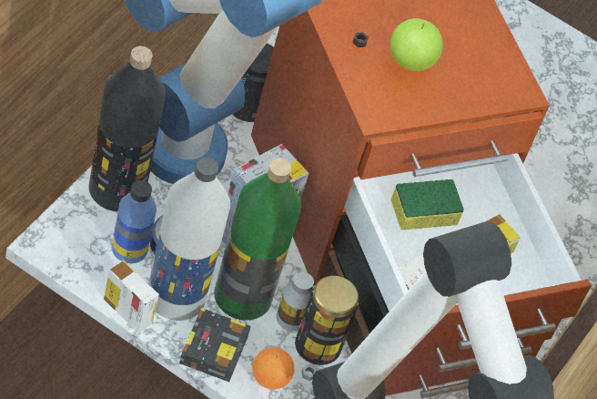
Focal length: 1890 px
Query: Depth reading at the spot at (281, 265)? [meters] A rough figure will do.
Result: about 2.7 meters
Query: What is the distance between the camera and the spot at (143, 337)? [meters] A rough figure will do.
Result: about 2.7 meters
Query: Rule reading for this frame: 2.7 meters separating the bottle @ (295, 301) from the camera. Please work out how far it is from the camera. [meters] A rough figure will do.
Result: 2.7 meters
